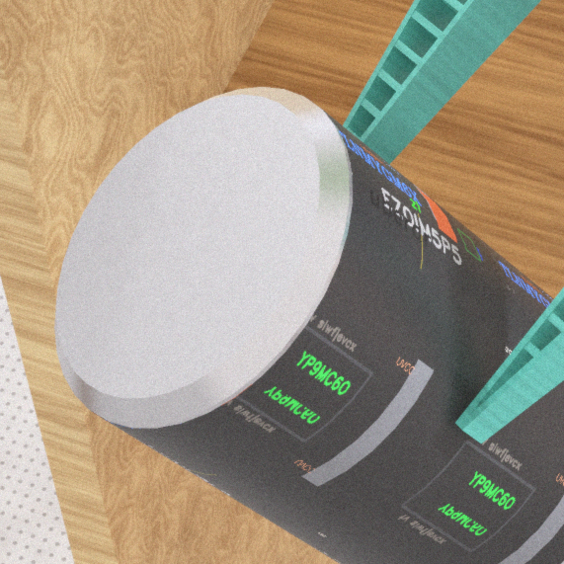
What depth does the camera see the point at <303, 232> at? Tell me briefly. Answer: The point at <303, 232> sits 0.458 m from the camera.
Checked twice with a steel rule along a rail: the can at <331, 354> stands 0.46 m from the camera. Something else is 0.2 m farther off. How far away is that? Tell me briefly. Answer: It works out to 0.66 m.
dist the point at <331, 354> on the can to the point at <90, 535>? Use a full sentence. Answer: Going straight from the point at <331, 354> on the can to the point at <90, 535> covers 0.493 m.
